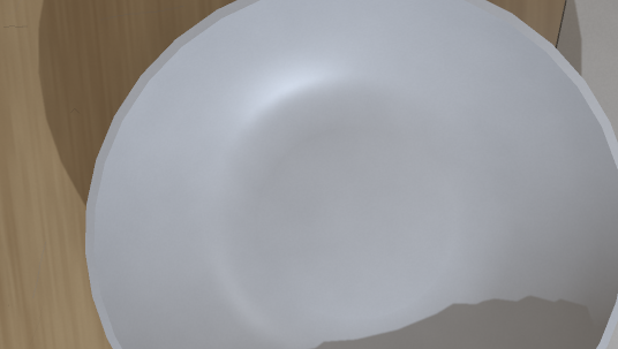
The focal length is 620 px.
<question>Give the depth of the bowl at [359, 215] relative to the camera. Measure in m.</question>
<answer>0.243 m</answer>
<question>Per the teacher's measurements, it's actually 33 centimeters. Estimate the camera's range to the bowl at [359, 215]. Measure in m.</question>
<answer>0.33 m</answer>
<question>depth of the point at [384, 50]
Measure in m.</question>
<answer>0.297 m</answer>
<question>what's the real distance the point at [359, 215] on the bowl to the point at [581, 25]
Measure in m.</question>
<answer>0.149 m</answer>
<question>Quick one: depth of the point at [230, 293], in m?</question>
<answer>0.338 m</answer>
